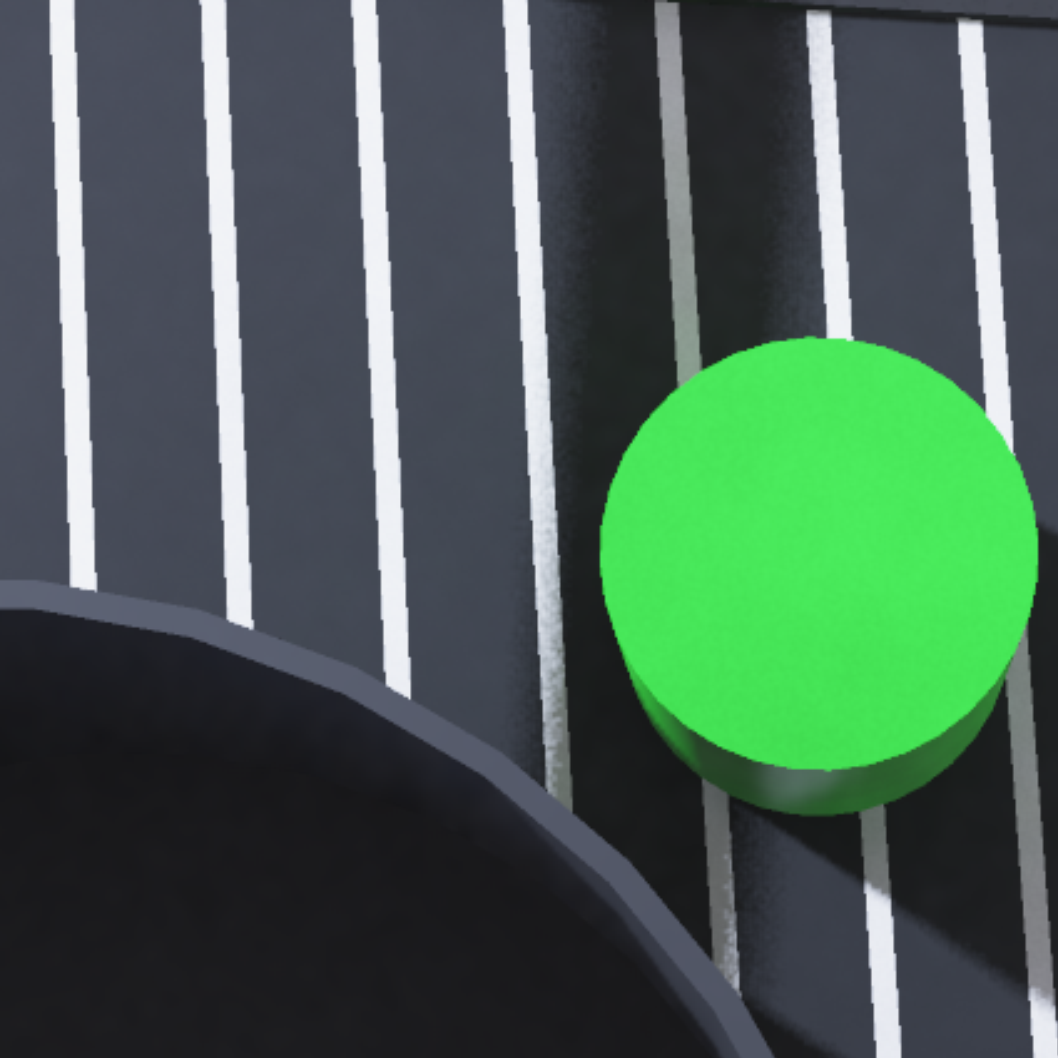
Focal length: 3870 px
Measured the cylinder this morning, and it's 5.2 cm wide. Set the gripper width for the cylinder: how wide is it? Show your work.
True size ~ 5.2 cm (your figure)
So the width is 5.2 cm.
